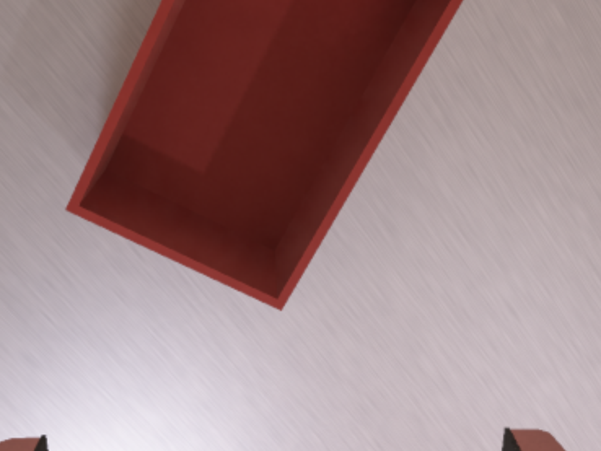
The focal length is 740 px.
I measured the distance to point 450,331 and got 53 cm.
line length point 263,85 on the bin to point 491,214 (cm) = 17.6
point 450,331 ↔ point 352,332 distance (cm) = 7
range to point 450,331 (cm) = 53
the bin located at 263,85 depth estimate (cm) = 46.2
